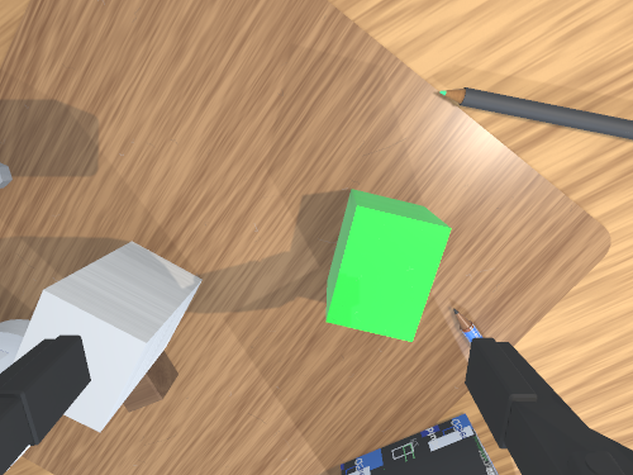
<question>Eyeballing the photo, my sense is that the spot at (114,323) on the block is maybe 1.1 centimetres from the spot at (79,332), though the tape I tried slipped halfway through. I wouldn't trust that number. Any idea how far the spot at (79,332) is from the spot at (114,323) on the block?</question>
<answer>1.5 centimetres</answer>
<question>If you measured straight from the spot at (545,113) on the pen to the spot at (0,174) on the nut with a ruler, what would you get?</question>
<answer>27.4 centimetres</answer>
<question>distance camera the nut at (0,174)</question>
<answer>19.7 centimetres</answer>
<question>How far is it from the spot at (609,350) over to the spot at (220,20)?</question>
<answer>27.5 centimetres</answer>
